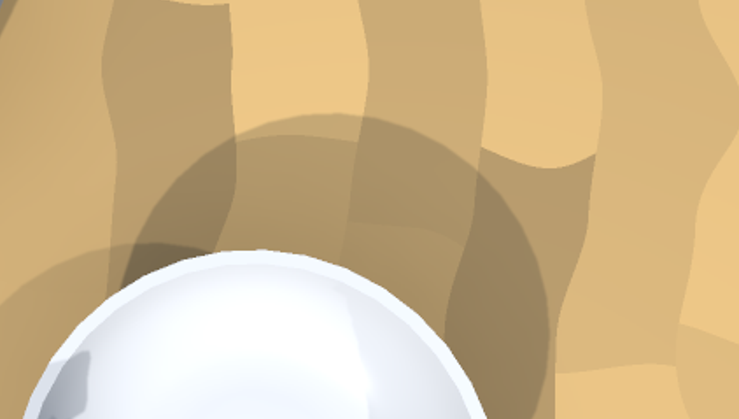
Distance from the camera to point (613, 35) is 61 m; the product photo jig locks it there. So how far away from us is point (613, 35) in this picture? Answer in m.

About 0.22 m, going by the photo. Is 61 m a typo?

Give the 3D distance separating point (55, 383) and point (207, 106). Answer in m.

Approximately 0.08 m.

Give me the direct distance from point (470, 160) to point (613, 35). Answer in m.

Somewhere around 0.049 m.

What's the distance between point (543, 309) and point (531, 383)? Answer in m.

My estimate is 0.018 m.

